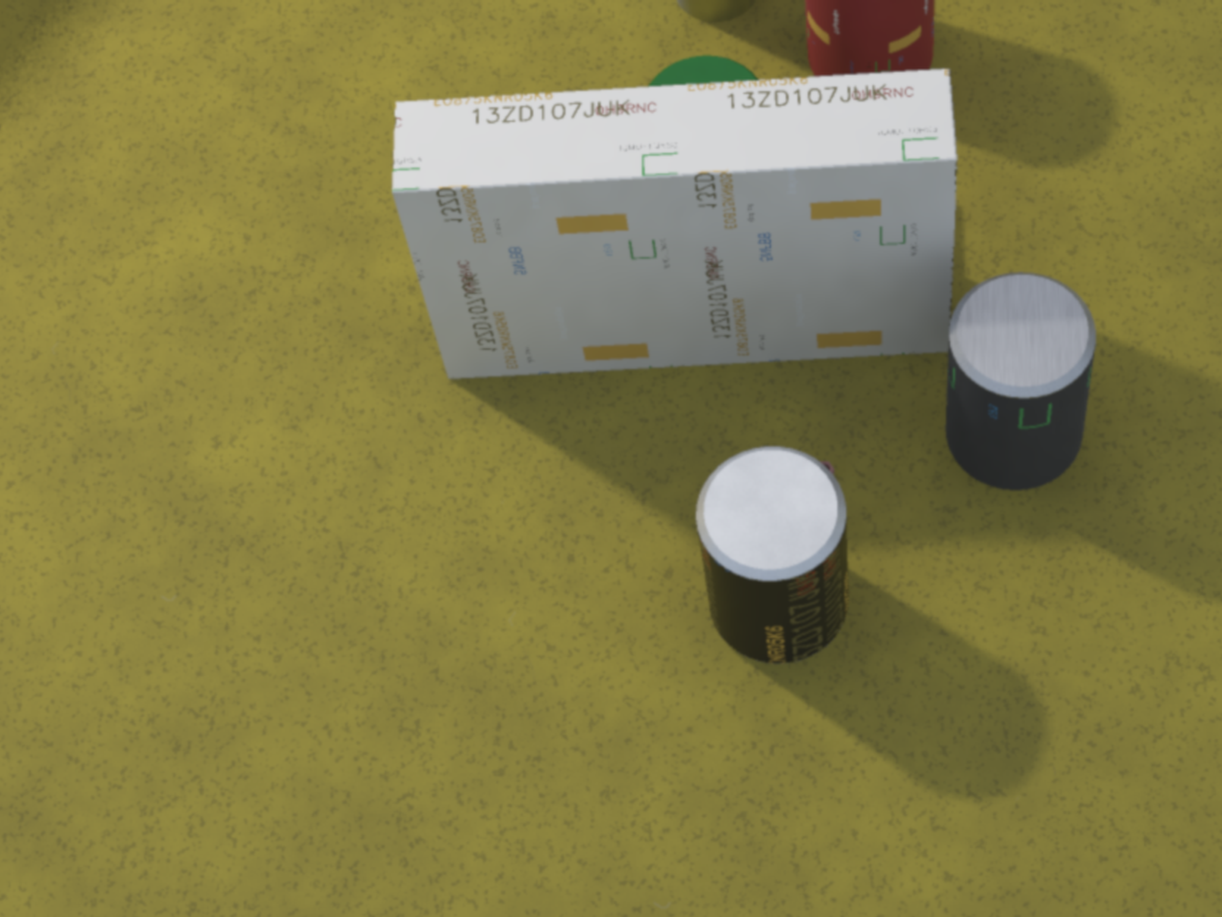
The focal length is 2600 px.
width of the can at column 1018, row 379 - 7cm.
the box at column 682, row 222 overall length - 28cm.
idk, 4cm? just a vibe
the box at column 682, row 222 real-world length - 28cm.
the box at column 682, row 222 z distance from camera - 132cm.
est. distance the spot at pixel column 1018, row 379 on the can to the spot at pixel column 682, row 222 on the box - 19cm.
